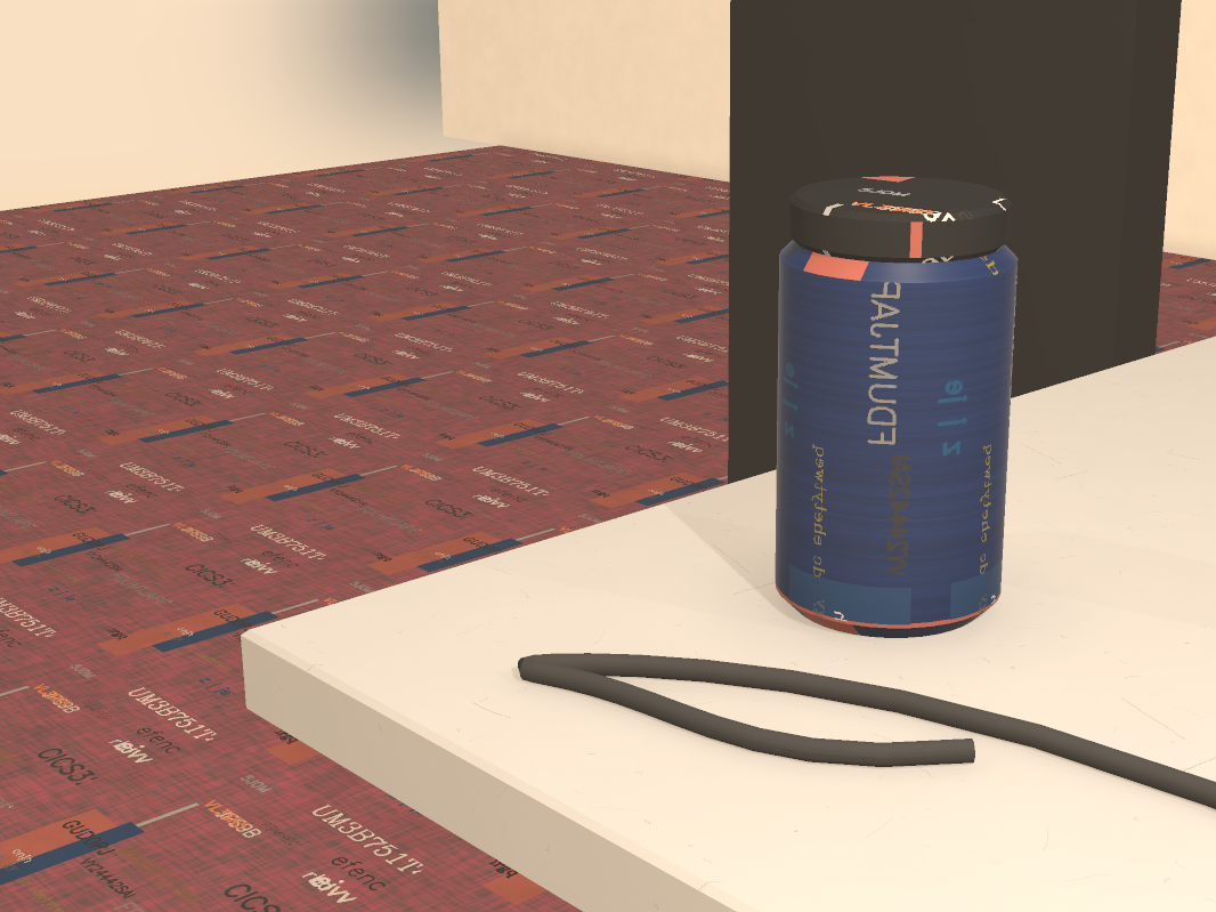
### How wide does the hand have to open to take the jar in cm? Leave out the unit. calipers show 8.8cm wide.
8.8

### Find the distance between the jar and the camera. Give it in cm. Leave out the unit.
71.3

